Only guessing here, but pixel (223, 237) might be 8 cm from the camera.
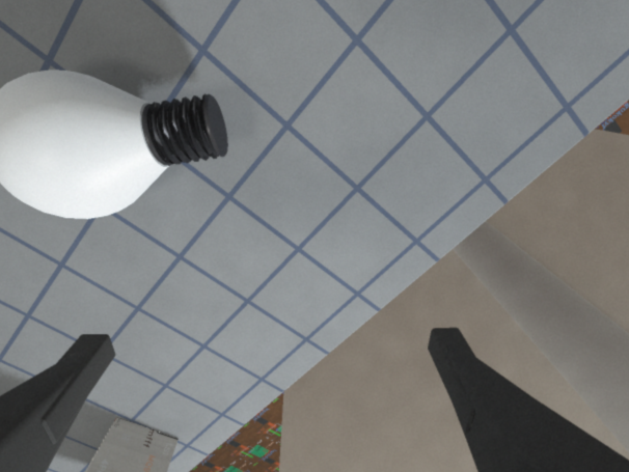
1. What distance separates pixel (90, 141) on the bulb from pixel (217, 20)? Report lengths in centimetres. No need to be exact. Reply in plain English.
About 8 cm apart.
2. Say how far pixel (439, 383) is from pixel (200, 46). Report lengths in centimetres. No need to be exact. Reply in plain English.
The distance is about 58 cm.
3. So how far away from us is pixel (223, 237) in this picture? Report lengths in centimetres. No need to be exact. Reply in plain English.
Maybe 19 cm.
